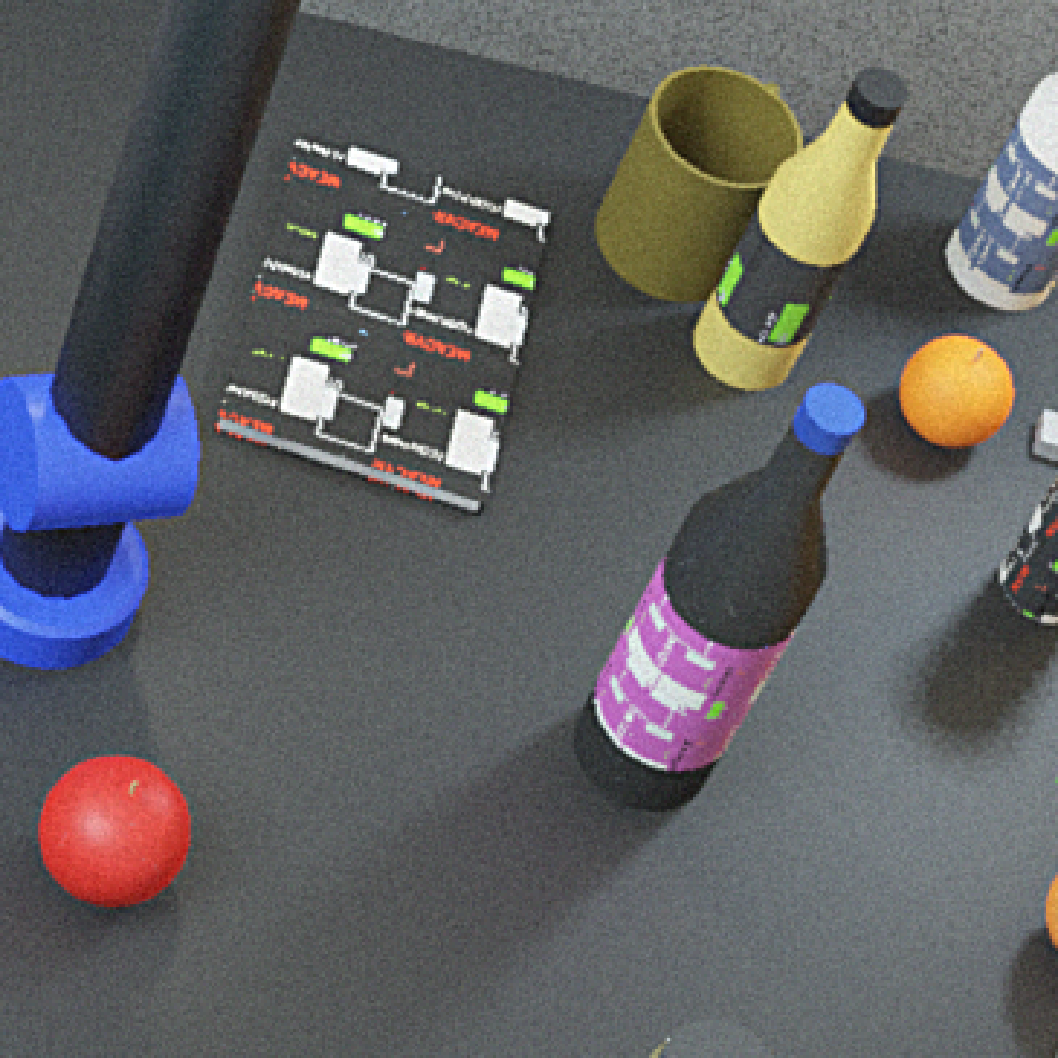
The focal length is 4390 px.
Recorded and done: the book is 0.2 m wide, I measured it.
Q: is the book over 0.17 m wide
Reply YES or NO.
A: YES
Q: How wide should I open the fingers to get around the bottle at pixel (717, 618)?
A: About 0.1 m
